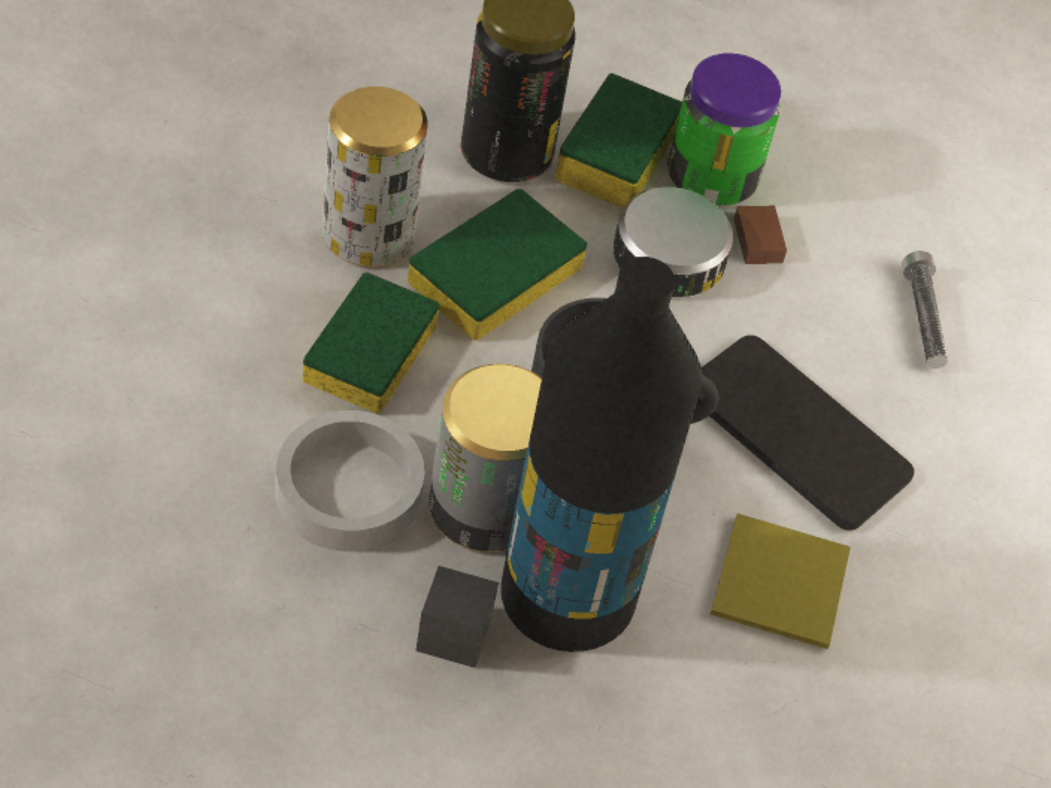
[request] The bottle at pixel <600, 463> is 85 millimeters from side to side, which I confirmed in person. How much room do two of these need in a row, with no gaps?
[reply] 170 millimeters
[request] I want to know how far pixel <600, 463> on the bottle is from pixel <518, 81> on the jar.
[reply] 404 millimeters
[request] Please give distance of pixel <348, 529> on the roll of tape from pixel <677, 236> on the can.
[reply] 339 millimeters
